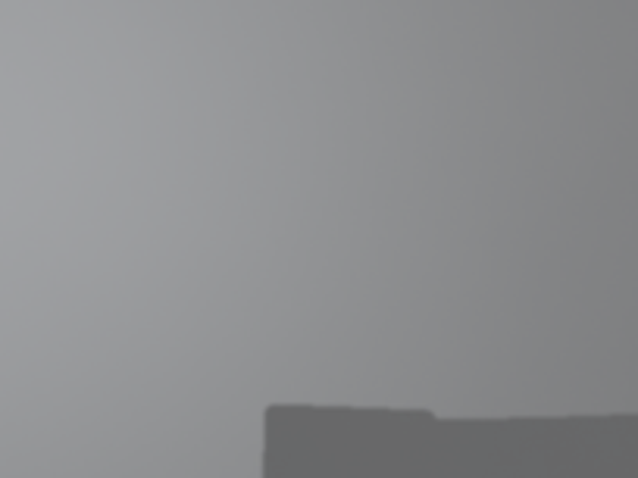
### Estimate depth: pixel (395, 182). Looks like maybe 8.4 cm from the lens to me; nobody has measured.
17 cm

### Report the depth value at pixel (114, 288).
17.6 cm

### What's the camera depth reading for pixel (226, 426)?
17.6 cm

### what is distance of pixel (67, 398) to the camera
17.8 cm

